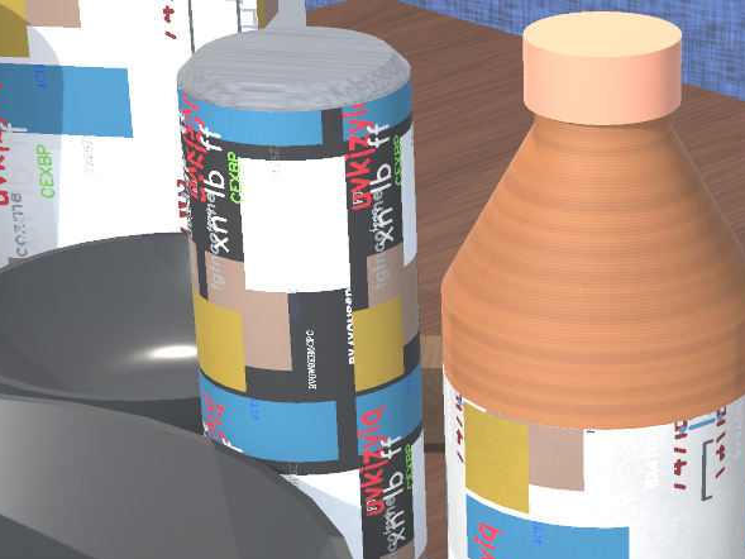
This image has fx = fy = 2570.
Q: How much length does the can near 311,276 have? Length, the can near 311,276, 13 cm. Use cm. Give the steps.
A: True span ≈ 13.0 cm (as stated)
There's nothing to calculate: the length is 13.0 cm.
